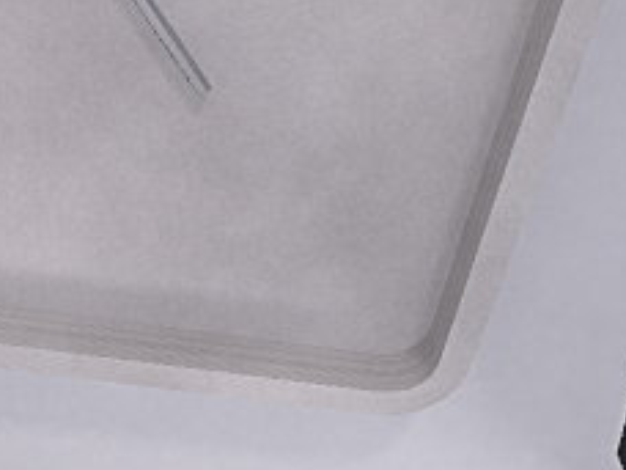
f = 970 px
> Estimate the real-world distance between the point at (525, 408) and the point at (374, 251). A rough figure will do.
7 cm
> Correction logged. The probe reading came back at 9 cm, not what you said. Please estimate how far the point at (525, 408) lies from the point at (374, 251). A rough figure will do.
9 cm
